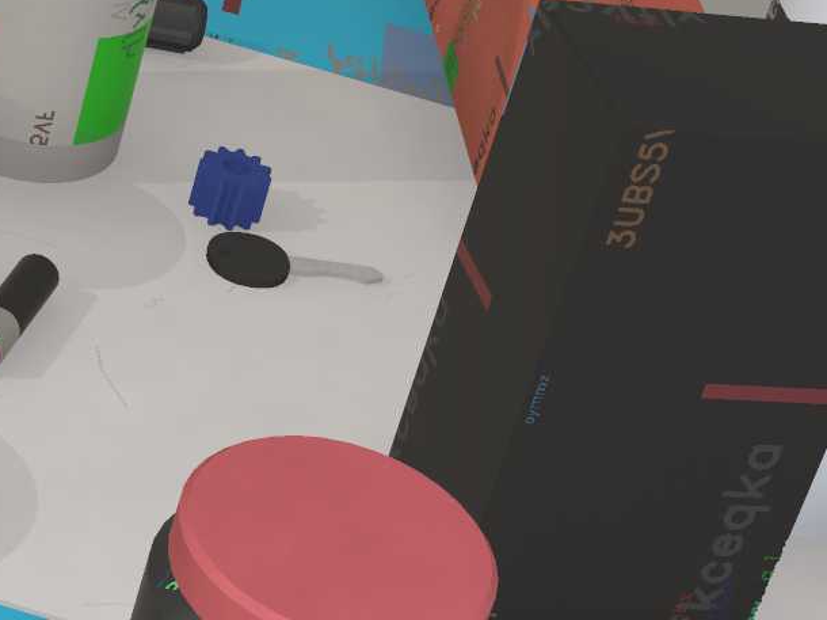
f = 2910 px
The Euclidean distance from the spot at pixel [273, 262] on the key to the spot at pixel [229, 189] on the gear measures 0.03 metres.
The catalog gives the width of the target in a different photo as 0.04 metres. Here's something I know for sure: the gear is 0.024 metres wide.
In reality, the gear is 0.024 metres wide.
